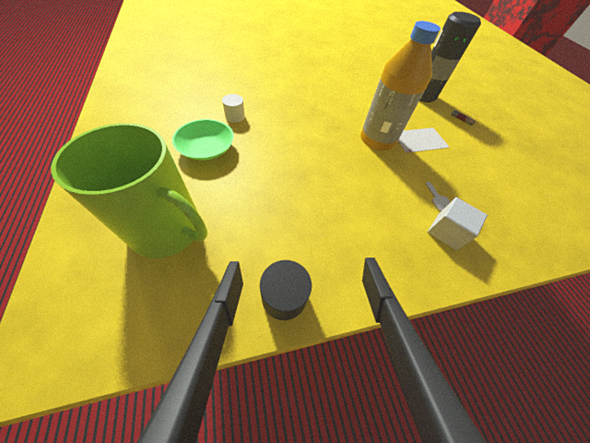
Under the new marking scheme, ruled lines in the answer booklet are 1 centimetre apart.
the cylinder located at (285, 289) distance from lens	22 centimetres
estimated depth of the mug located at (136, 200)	19 centimetres
